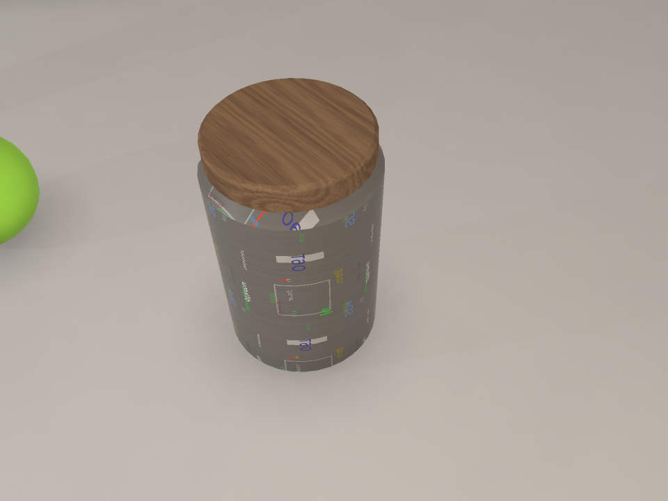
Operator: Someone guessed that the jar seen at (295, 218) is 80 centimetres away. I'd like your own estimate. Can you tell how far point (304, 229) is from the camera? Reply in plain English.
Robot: The depth of point (304, 229) is 25 centimetres.
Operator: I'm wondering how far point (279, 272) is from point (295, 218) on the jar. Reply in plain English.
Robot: The direct distance between point (295, 218) on the jar and point (279, 272) works out to 3.2 centimetres.
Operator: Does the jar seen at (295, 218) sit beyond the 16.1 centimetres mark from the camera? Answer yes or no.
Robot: yes
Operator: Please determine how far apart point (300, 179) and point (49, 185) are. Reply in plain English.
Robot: In the real scene, point (300, 179) and point (49, 185) are separated by 28.6 centimetres, point to point.
